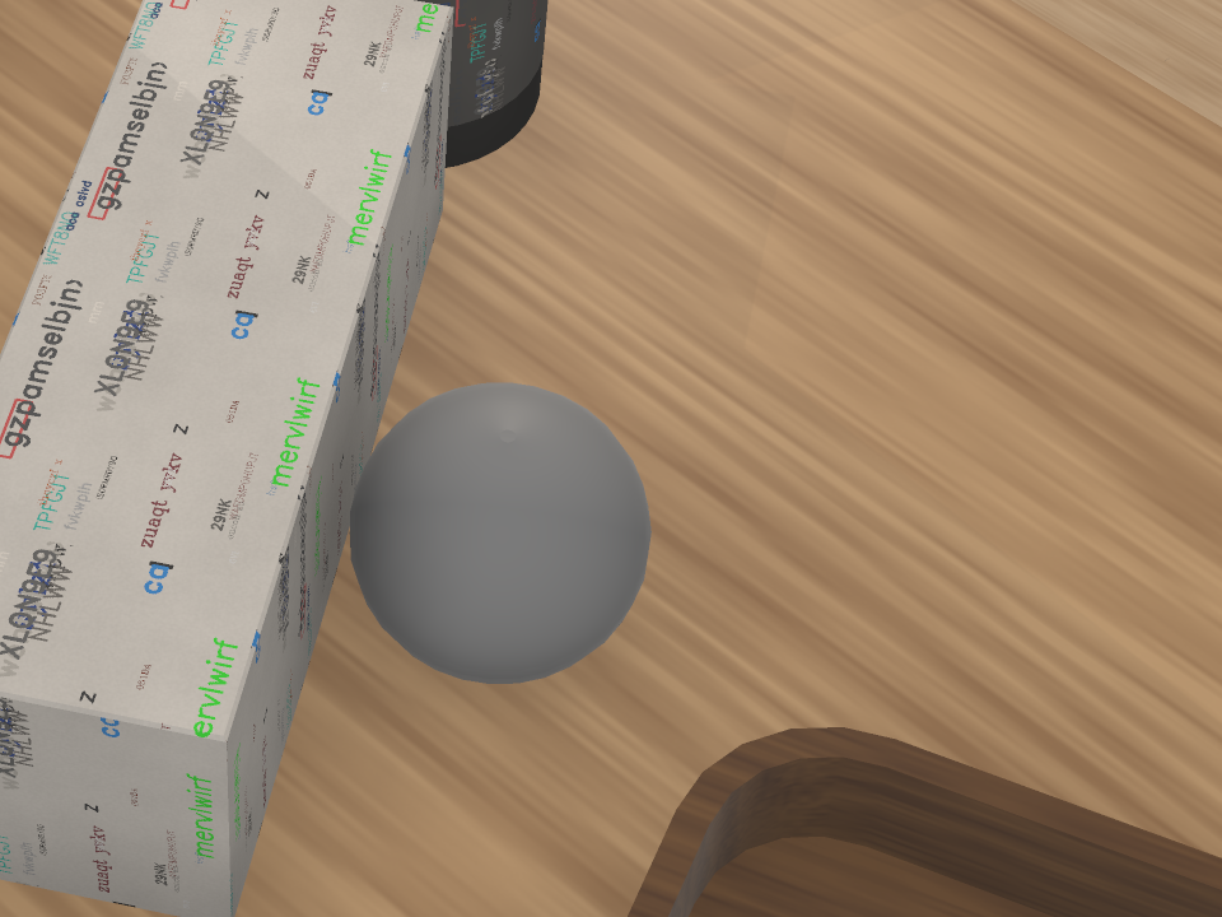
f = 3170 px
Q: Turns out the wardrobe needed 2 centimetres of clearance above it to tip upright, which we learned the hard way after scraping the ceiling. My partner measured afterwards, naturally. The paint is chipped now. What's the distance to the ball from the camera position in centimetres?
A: The ball is at a depth of 67 centimetres.
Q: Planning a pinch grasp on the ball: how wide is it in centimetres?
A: The width of the ball is 7 centimetres.
